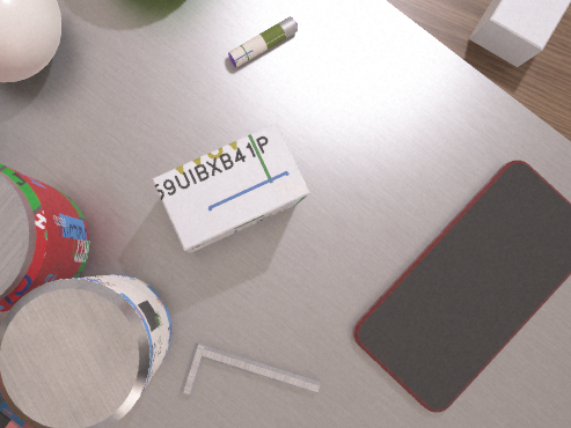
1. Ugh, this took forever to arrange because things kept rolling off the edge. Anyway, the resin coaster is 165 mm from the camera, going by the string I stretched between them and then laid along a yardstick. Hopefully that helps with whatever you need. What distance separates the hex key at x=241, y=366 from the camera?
389 mm
